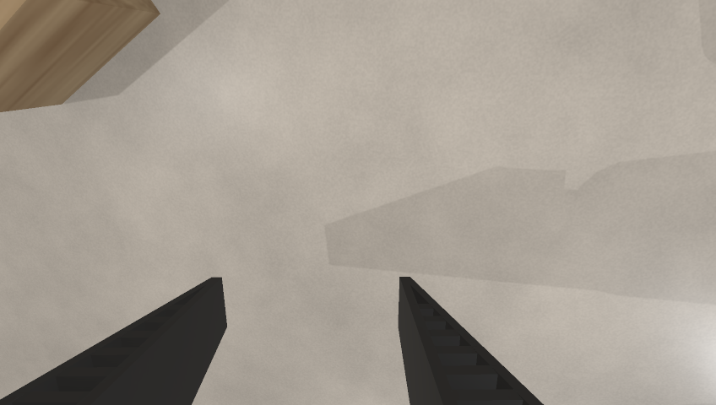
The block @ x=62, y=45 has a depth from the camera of 98 mm.
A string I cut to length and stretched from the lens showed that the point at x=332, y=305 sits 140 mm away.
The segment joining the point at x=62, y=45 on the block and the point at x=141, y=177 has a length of 49 mm.
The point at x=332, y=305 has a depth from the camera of 140 mm.
